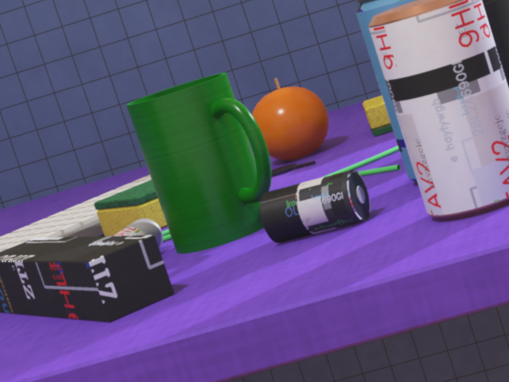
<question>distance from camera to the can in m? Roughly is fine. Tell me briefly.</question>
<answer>It's roughly 0.86m from the lens.</answer>
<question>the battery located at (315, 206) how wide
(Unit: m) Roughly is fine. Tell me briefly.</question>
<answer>Just about 0.03m.</answer>
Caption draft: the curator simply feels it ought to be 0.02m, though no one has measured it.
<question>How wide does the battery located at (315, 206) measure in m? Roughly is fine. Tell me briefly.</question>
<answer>I'd estimate 0.03m.</answer>
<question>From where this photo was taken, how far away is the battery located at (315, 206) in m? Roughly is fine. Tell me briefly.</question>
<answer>The battery located at (315, 206) sits about 0.96m away.</answer>
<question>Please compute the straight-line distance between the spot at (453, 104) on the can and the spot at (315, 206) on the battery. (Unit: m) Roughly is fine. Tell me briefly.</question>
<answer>My estimate is 0.14m.</answer>
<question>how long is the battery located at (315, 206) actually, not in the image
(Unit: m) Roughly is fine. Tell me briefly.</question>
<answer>Around 0.07m, longest side.</answer>
